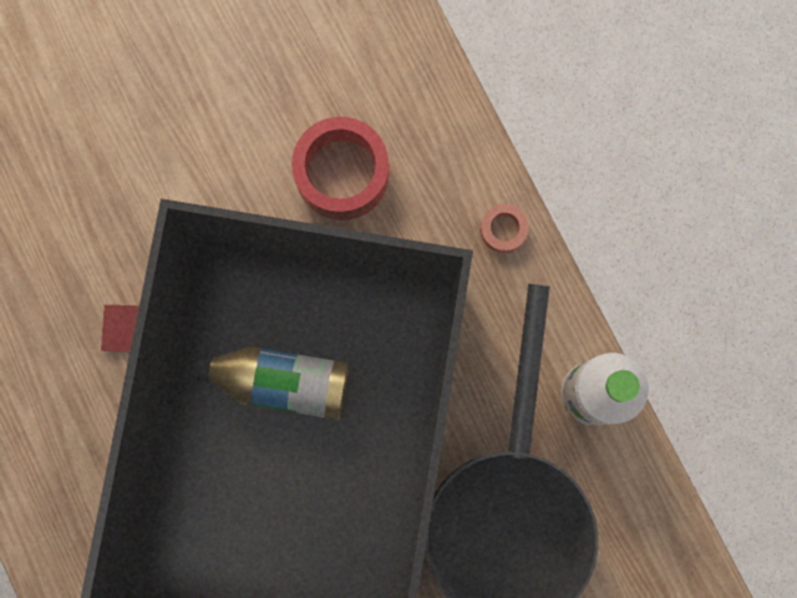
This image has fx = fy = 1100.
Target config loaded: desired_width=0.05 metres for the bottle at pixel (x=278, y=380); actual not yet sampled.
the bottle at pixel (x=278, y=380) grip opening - 0.06 metres
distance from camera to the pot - 1.17 metres
